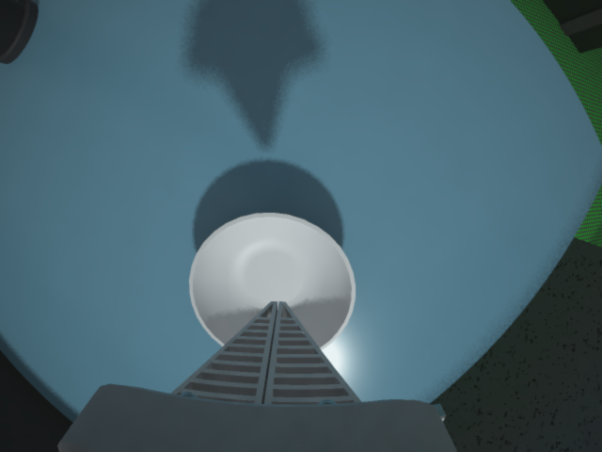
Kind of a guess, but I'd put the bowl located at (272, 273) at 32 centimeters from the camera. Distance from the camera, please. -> roughly 24.2 centimeters
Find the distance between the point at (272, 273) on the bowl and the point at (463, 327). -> roughly 21.4 centimeters
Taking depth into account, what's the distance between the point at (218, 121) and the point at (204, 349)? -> roughly 21.8 centimeters
